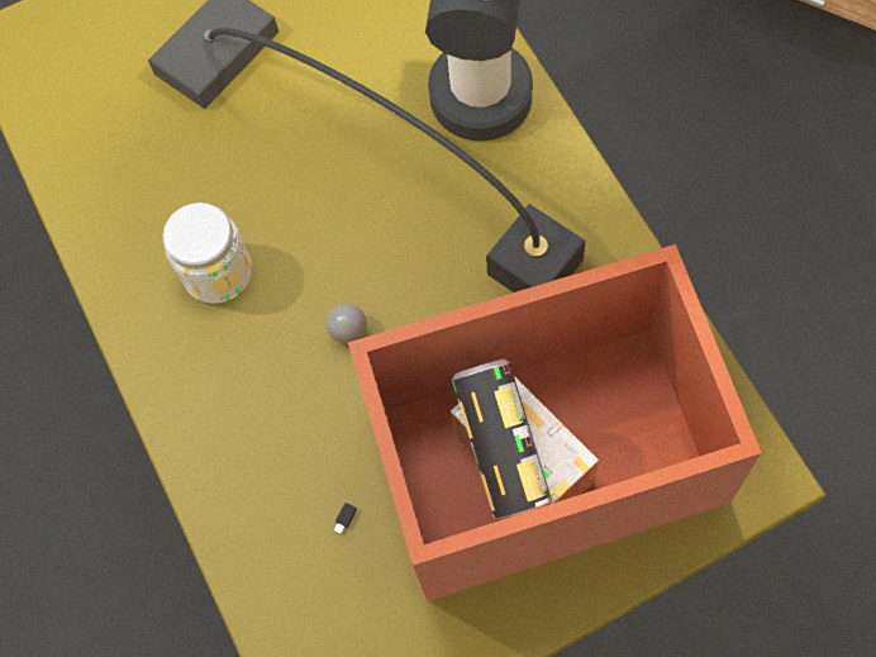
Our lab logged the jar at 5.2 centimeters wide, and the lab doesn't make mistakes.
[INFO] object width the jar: 5.2 centimeters
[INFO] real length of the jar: 7.9 centimeters
